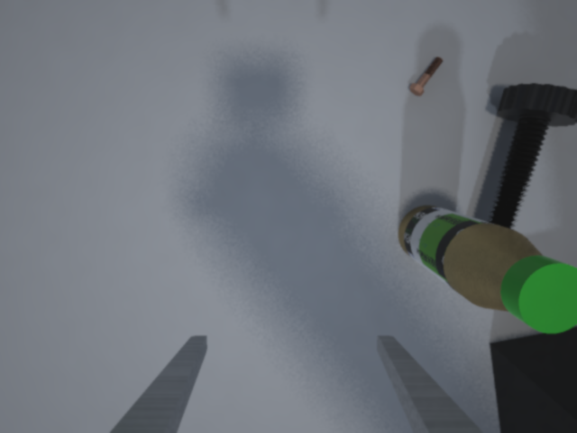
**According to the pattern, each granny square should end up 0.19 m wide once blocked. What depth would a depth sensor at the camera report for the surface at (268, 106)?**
0.275 m

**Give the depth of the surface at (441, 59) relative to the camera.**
0.265 m

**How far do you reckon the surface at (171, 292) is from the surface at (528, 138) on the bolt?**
0.282 m

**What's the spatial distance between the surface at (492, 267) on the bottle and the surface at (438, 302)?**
0.136 m

